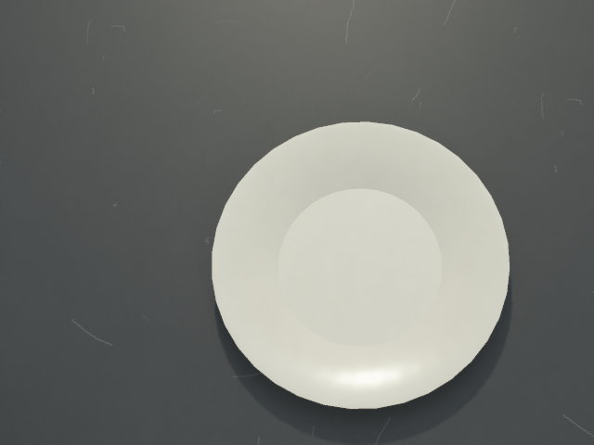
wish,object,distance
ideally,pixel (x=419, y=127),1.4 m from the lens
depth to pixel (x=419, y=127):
0.623 m
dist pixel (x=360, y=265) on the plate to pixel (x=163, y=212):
0.109 m
